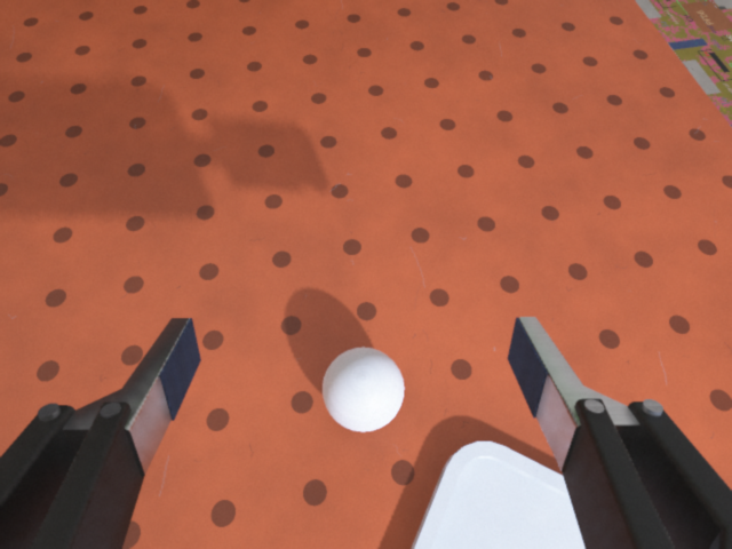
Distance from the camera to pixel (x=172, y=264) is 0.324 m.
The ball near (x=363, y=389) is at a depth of 0.24 m.
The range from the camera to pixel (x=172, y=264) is 0.324 m.
